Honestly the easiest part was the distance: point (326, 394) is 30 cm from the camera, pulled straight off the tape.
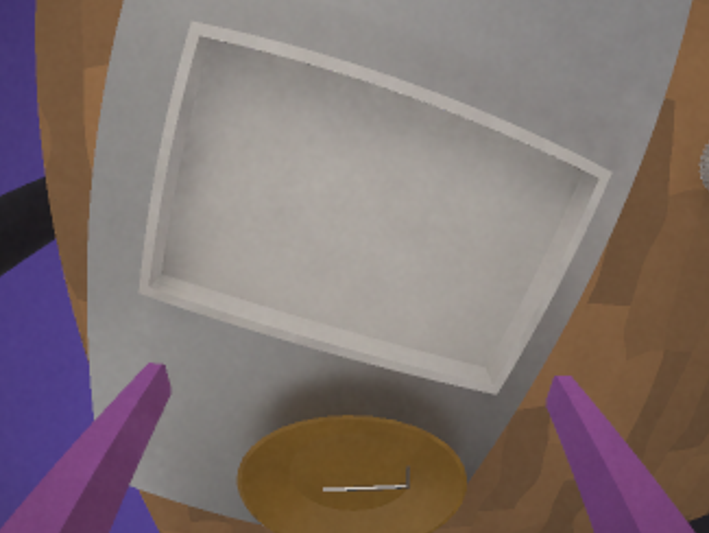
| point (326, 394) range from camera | 30 cm |
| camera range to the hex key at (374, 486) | 33.3 cm |
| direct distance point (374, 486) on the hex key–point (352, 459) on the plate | 3.7 cm |
